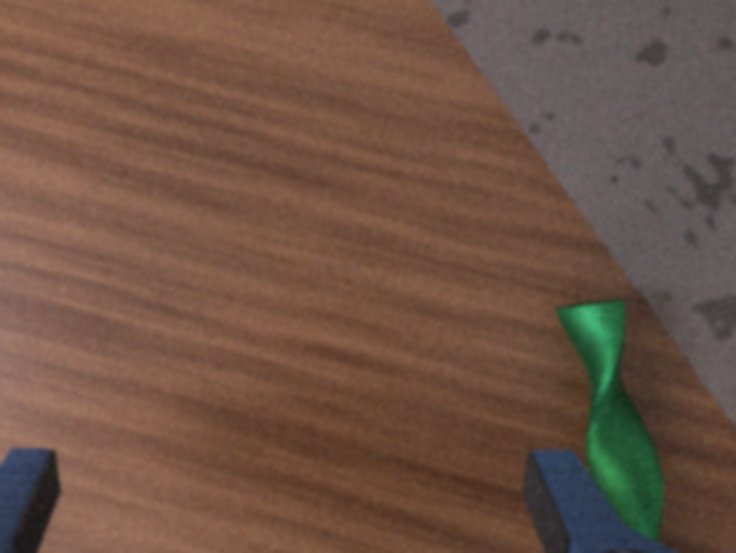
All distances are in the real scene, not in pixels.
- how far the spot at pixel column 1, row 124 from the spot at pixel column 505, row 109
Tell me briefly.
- They're about 108 mm apart.
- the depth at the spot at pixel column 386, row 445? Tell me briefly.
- Roughly 160 mm from the viewpoint.
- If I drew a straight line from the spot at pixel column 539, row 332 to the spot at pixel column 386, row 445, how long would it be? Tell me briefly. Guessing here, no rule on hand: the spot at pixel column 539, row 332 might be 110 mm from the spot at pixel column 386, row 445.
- Approximately 39 mm.
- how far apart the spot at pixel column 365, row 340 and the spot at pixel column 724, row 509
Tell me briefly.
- I get 77 mm.
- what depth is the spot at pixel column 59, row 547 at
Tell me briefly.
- Roughly 158 mm.
